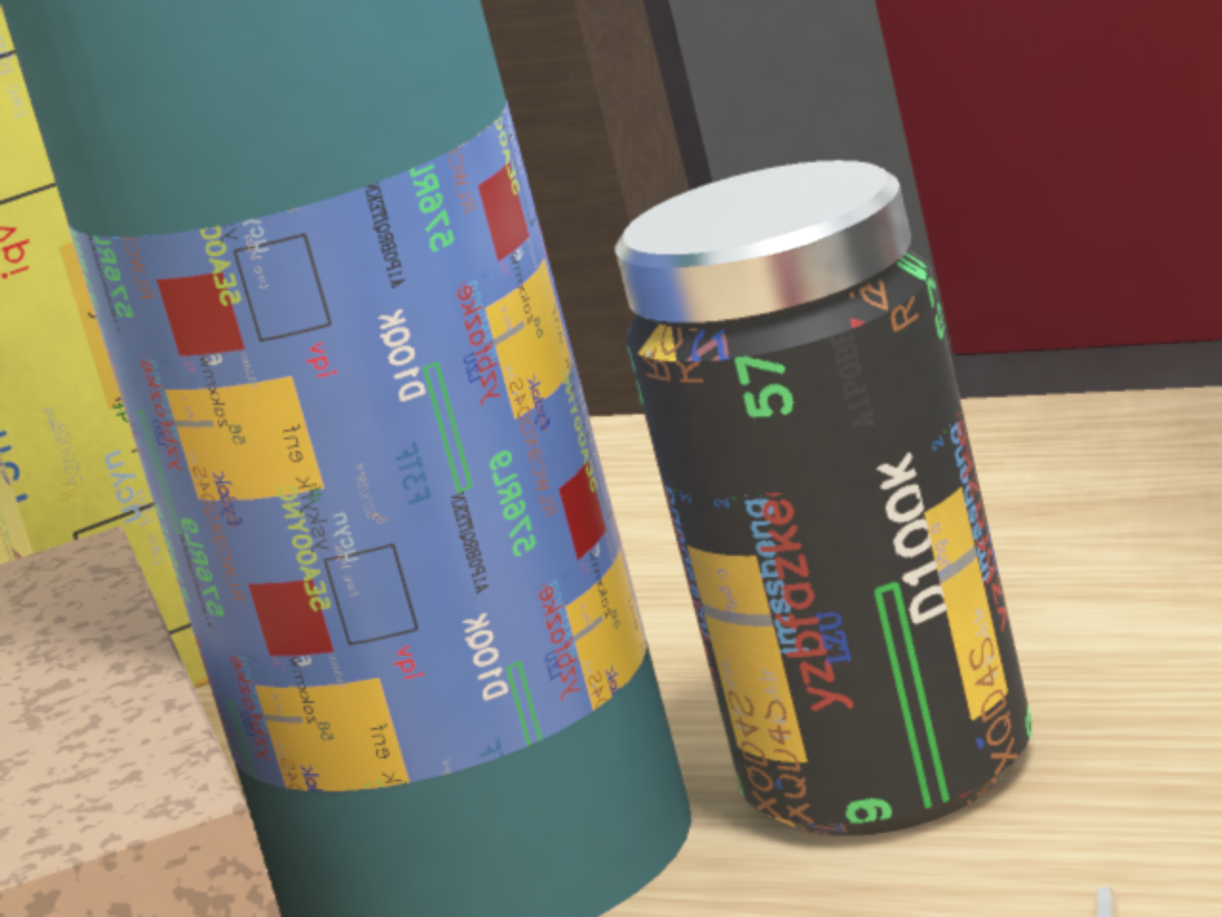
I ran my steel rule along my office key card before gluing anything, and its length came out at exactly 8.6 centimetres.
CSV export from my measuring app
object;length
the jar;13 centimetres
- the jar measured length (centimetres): 13
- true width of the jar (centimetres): 5.8
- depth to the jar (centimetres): 62.5
